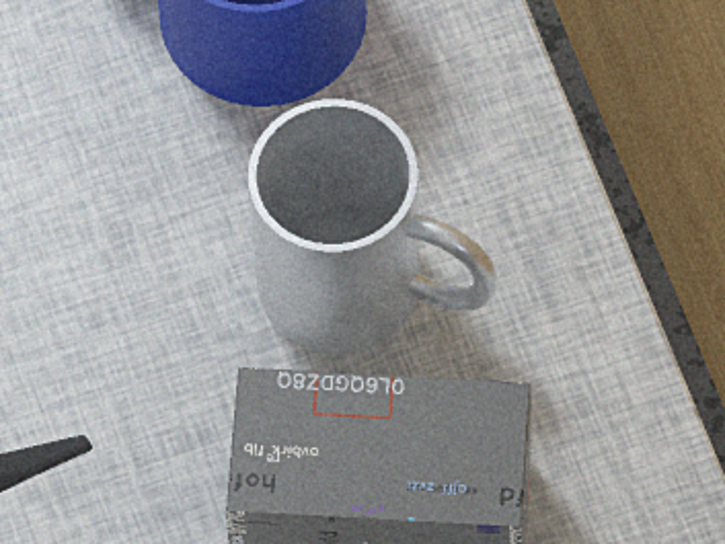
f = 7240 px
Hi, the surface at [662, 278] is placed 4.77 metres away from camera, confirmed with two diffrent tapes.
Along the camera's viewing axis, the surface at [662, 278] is 4.77 metres out.
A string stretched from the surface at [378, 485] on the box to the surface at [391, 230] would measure 0.13 metres.
